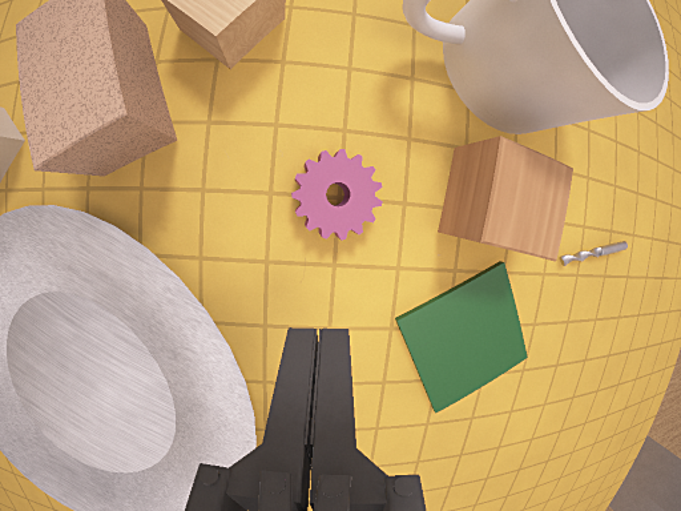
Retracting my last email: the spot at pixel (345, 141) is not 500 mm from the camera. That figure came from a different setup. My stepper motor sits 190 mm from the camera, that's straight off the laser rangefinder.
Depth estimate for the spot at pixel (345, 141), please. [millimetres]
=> 162 millimeters.
